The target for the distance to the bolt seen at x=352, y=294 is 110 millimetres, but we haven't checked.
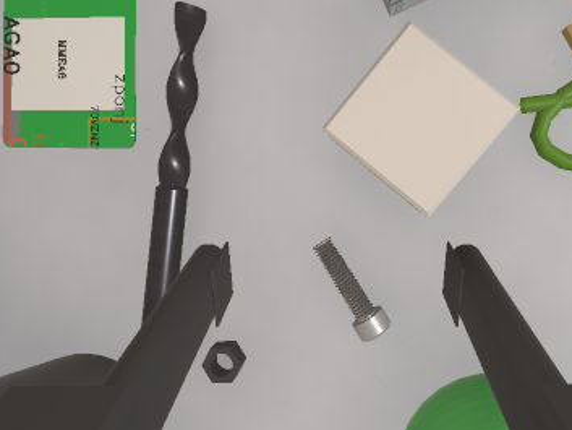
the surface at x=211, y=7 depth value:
162 millimetres
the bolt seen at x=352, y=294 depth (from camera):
148 millimetres
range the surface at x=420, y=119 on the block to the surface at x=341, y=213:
55 millimetres
